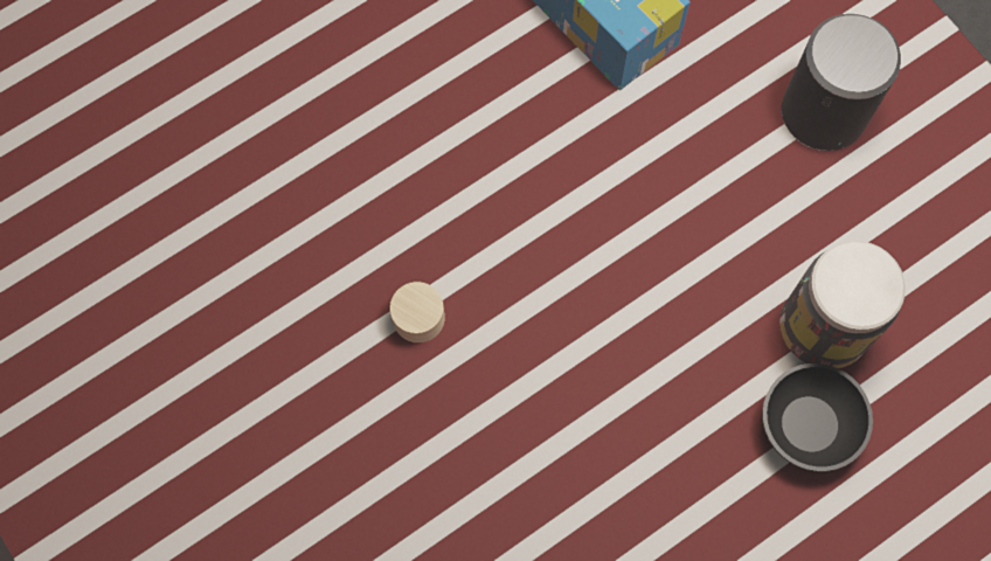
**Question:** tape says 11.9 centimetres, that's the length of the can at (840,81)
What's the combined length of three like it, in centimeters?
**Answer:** 35.7 centimetres

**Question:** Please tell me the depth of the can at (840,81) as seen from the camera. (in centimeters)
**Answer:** 103.9 centimetres

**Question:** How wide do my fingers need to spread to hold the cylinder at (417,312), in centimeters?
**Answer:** 4.1 centimetres

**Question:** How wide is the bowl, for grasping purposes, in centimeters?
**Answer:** 8.1 centimetres

